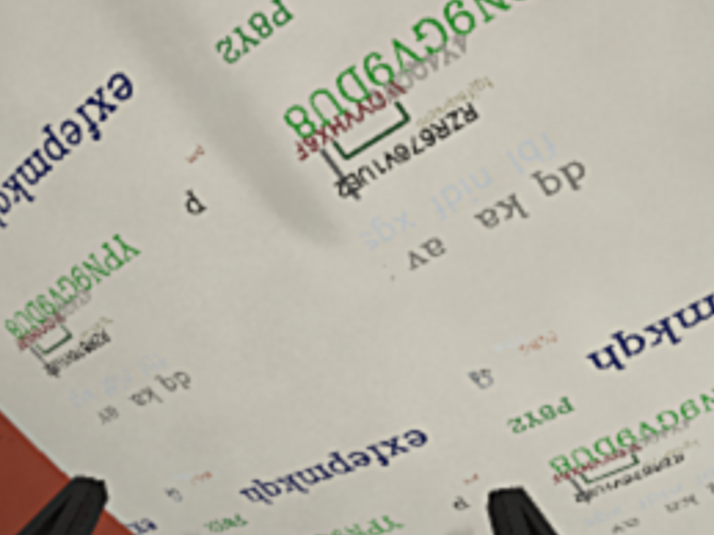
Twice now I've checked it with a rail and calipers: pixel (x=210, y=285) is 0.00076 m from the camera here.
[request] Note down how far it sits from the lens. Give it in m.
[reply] That 0.00076 m doesn't fit this picture. I'd estimate 0.118 m.
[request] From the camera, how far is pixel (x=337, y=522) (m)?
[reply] Approximately 0.151 m.
